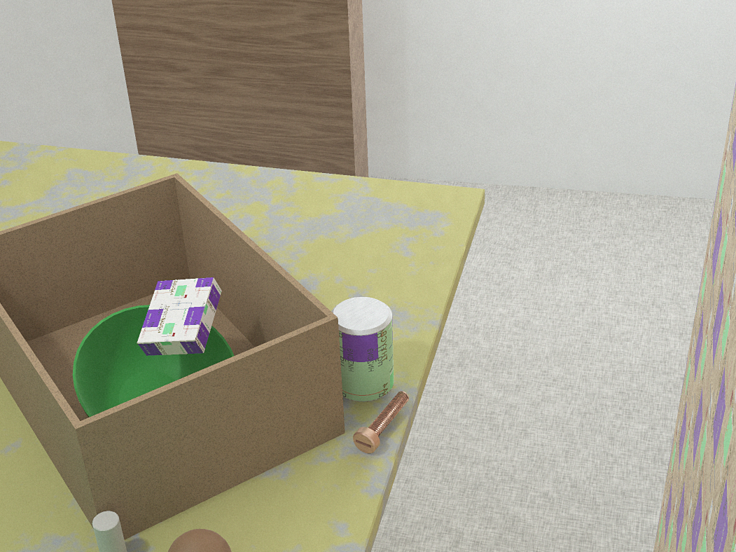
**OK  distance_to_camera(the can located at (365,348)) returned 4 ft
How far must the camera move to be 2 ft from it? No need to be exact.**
2 ft.

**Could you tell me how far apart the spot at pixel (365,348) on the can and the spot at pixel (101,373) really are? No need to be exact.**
About 1 ft.

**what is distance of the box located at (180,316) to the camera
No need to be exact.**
About 4 ft.

